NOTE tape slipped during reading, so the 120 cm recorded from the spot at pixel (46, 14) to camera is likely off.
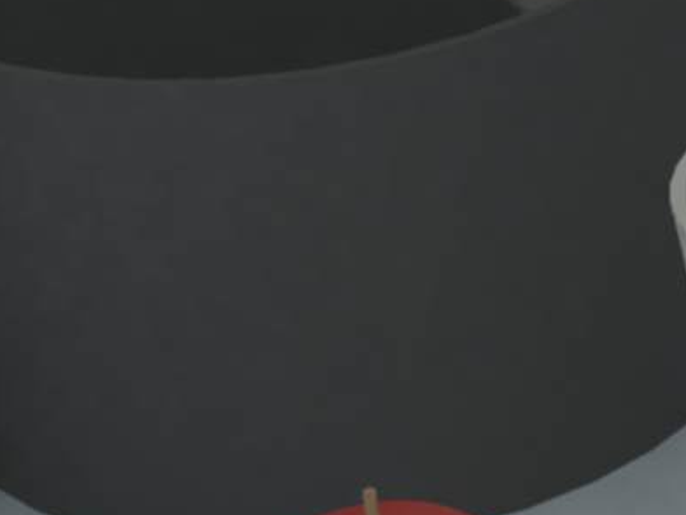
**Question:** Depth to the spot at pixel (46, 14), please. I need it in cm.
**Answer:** 119.7 cm

